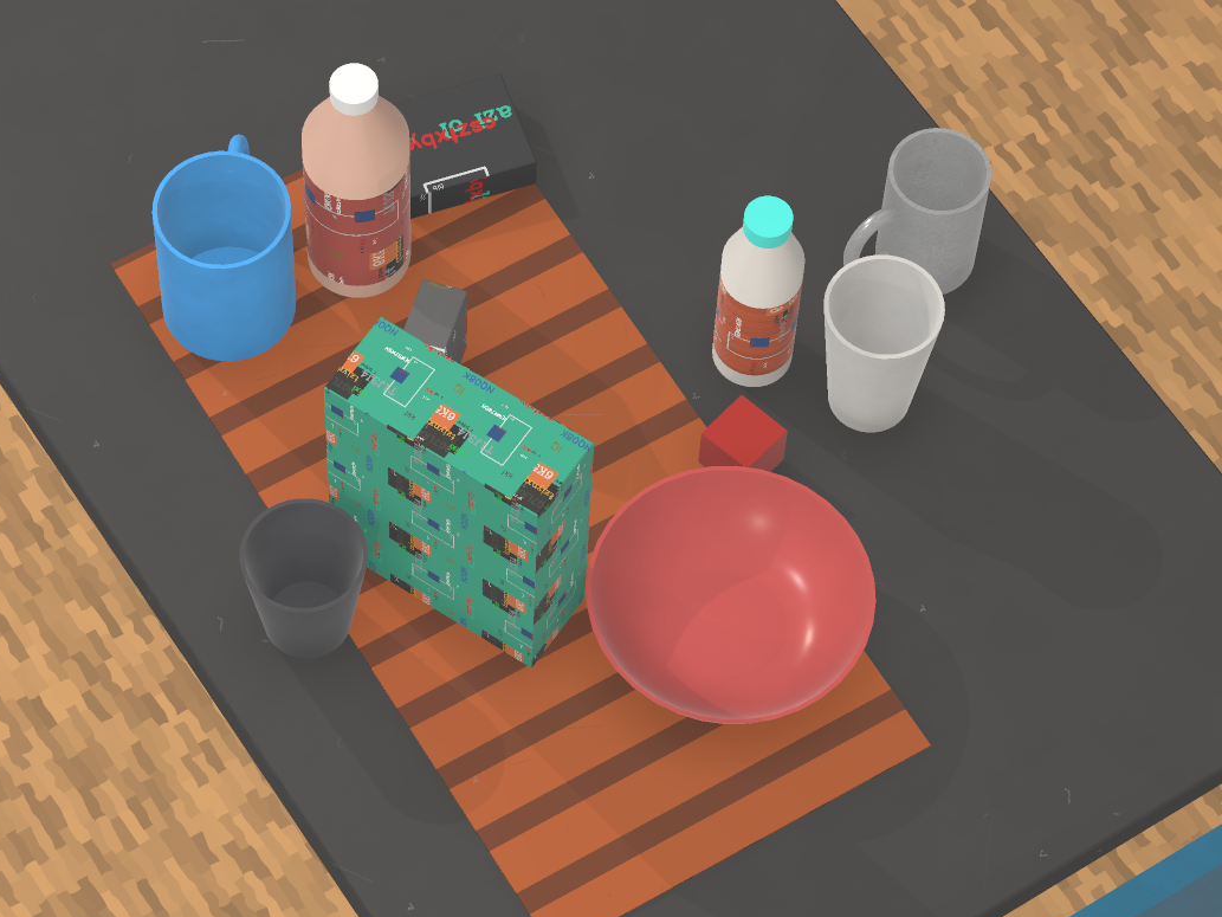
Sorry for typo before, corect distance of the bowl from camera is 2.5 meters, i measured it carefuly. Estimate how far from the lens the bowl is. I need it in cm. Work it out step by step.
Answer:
Depth = 250.0 cm, as given
There's nothing to calculate: the depth is 250.0 cm.
